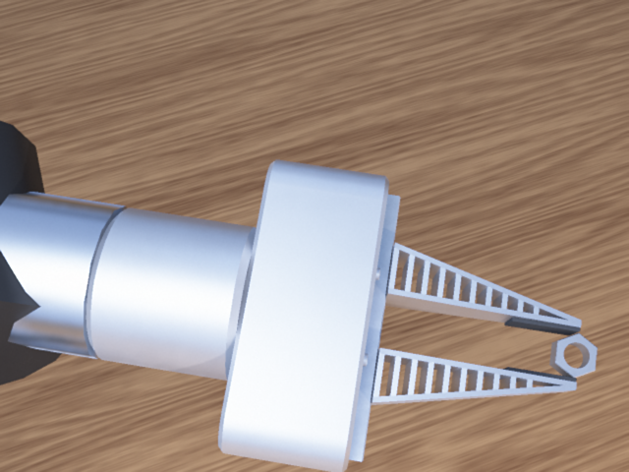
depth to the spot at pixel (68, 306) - 293mm
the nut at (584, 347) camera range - 312mm
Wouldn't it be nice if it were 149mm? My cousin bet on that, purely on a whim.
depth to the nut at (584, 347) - 312mm
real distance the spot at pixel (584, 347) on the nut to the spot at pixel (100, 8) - 687mm
